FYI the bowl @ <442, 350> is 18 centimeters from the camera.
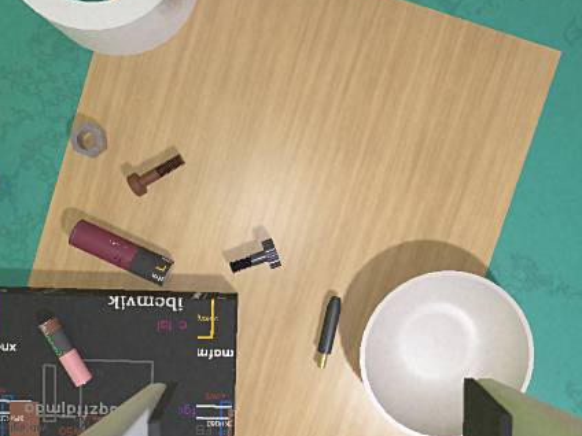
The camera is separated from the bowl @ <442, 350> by 18 centimeters.
